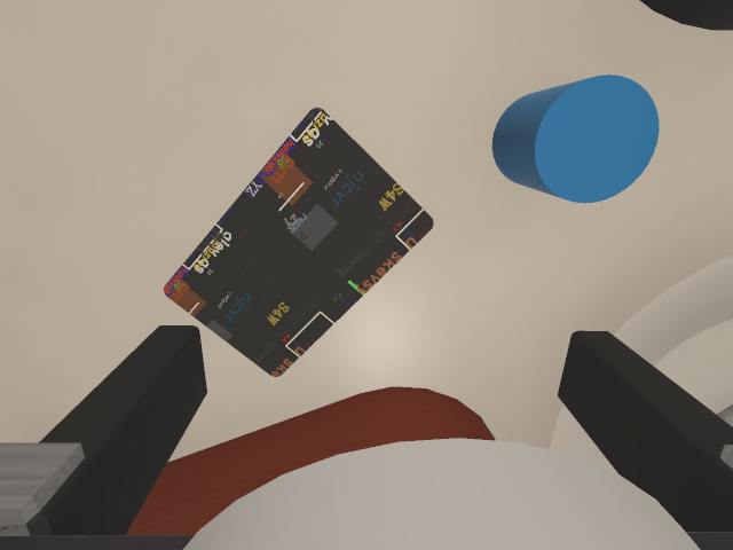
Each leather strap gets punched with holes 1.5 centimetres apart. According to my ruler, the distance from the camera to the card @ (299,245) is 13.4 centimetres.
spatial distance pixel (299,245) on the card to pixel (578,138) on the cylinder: 8.7 centimetres
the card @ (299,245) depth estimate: 13.4 centimetres
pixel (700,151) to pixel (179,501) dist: 21.2 centimetres
